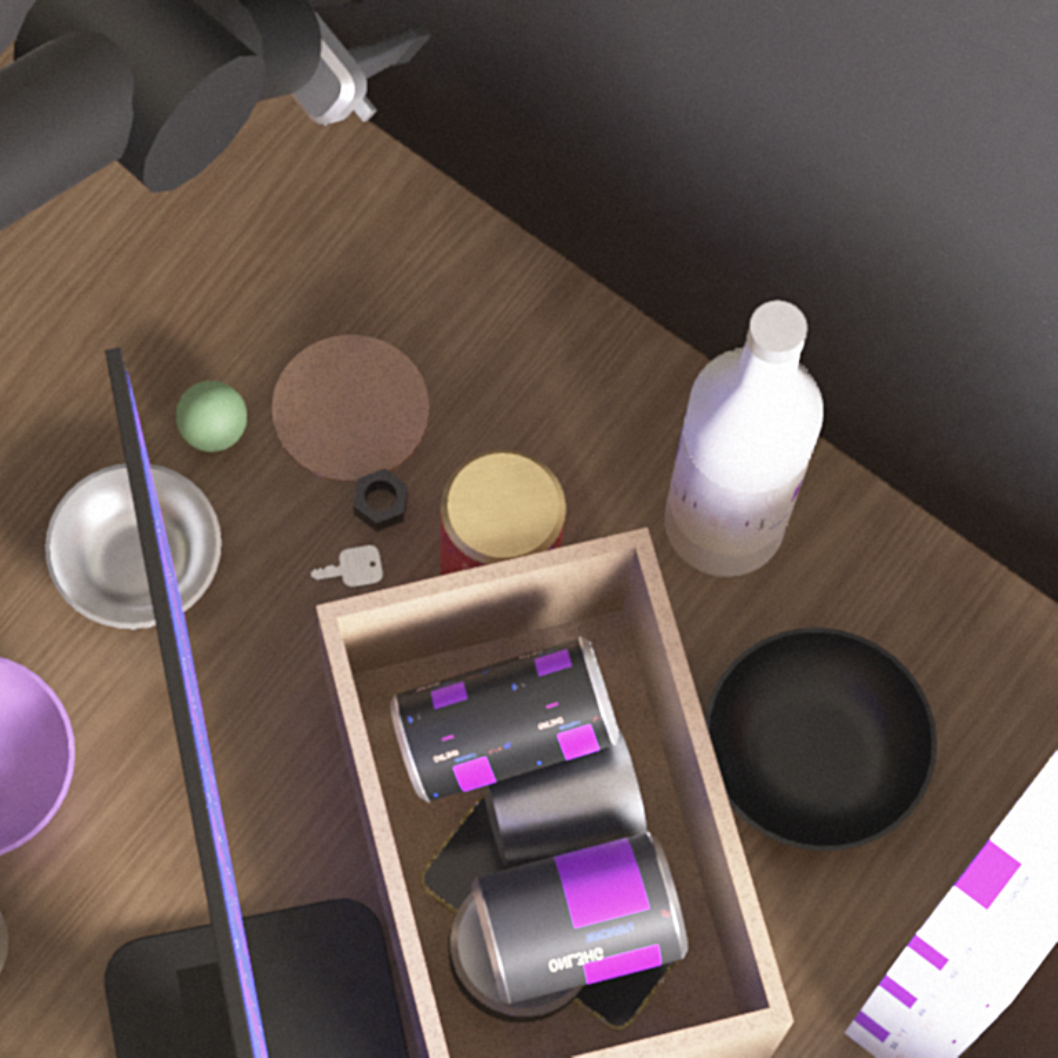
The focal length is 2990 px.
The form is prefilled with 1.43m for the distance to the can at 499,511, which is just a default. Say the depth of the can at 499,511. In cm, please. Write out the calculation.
Actual span: about 7.4 cm
Endpoints: (441, 519), (561, 490)
Apparent span = sqrt((561 - 441)^2 + (519 - 490)^2) = 123 px
Depth = focal length * actual span / apparent span = 2990 * 7.4 / 123 = 179.9 cm
